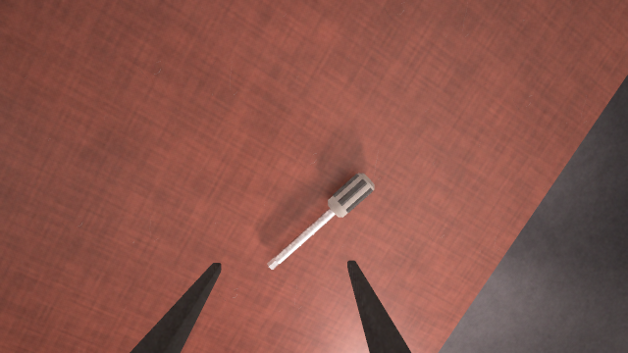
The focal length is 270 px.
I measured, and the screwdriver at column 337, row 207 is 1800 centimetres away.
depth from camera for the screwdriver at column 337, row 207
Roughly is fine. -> That 1800 centimetres doesn't fit this picture. I'd estimate 25 centimetres.
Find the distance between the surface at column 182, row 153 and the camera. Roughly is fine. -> 25 centimetres
